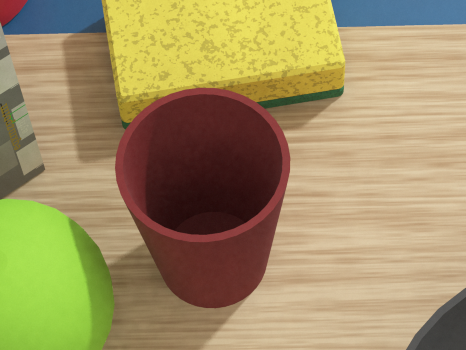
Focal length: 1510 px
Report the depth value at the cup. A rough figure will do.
Estimated at 0.64 meters.
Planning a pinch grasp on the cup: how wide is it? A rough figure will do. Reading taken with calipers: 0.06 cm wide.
About 0.06 meters, going by the photo. Is 0.06 cm a typo?
